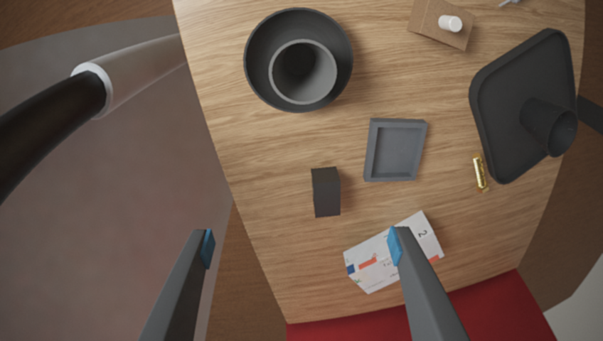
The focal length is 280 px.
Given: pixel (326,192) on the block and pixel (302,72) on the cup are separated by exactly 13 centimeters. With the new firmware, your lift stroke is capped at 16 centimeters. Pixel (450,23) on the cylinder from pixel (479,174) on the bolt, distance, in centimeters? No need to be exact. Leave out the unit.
22

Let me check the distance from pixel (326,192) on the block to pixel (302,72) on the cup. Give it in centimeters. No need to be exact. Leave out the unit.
13

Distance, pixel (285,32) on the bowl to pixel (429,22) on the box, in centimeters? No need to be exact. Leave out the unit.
13

